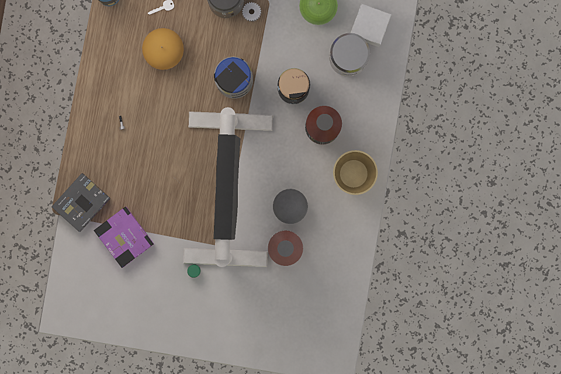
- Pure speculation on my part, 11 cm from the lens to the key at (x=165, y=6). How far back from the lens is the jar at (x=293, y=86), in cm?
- 383 cm
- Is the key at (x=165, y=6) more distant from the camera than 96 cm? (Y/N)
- Y
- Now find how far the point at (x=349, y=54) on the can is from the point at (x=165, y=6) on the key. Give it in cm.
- 38 cm
